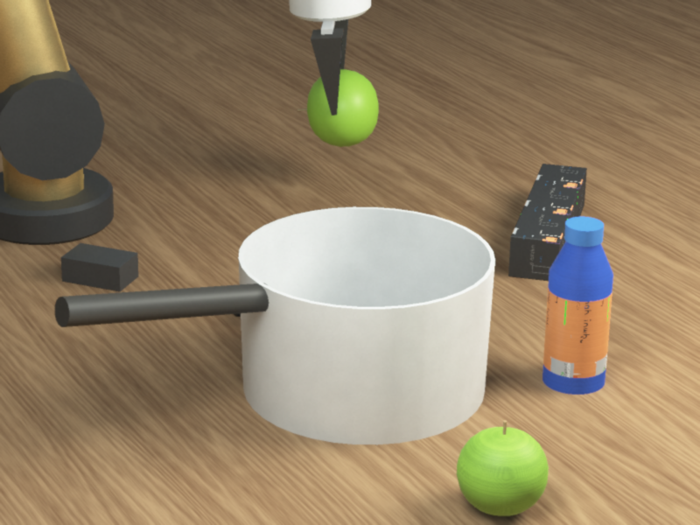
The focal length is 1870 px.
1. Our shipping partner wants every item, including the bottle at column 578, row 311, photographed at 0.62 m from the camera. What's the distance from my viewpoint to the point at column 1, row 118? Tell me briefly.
That's 1.7 m.
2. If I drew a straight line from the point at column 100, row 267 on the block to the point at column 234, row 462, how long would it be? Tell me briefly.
About 0.34 m, straight-line.
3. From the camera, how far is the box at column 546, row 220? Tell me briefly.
About 1.73 m.
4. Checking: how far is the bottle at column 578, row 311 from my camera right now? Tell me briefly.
Around 1.47 m.
